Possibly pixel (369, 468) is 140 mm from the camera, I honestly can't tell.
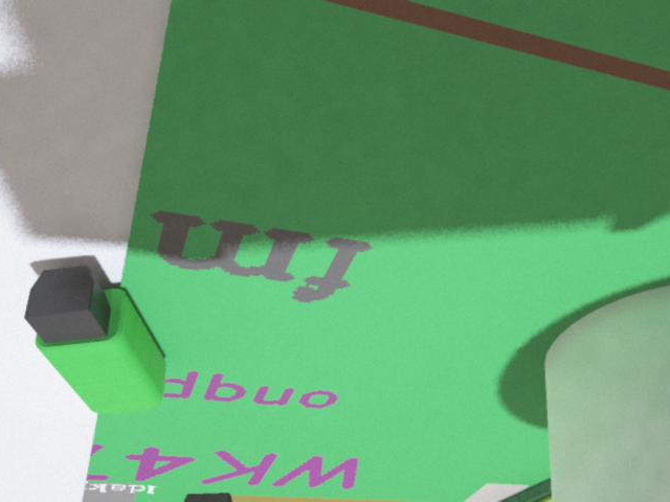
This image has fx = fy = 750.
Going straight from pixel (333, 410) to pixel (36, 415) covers 87 mm.
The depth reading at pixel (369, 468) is 272 mm.
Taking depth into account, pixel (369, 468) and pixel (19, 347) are 133 mm apart.
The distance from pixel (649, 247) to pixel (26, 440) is 190 mm.
